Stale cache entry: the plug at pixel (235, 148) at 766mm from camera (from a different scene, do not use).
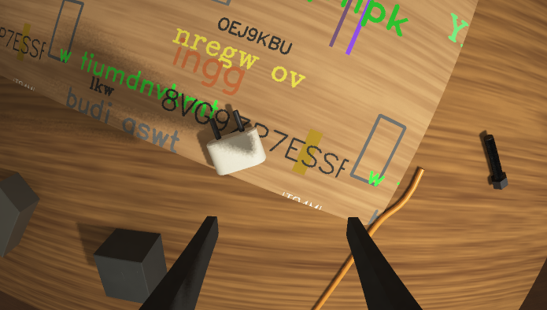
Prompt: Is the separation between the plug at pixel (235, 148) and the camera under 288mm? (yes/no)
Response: Yes.

